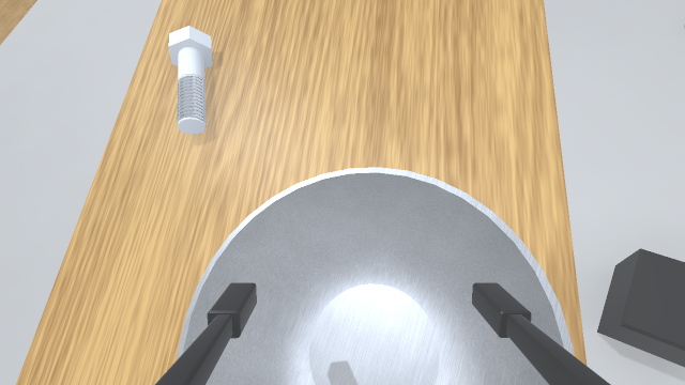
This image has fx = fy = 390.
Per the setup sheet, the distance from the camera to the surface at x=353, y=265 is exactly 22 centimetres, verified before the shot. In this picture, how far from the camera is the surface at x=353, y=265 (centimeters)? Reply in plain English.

That's 22 centimetres.

